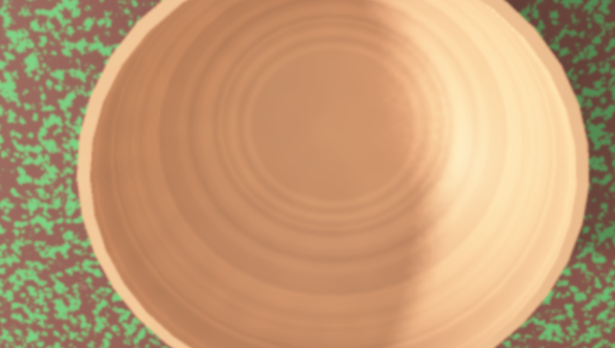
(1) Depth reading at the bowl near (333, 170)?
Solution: Roughly 23.3 cm.
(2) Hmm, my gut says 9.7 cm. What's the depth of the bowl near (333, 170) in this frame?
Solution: Roughly 23.3 cm.
